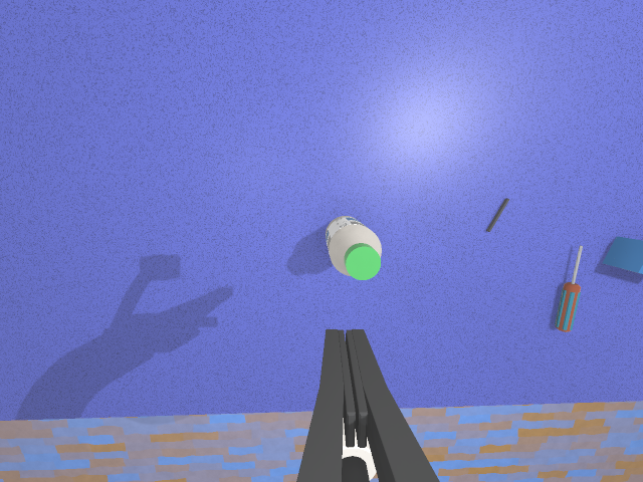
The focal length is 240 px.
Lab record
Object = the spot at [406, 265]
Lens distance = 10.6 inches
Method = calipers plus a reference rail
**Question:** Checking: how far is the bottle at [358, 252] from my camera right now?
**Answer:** 6.3 inches

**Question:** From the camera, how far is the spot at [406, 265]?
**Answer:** 10.6 inches

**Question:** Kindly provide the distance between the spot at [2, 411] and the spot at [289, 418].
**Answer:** 40.7 inches

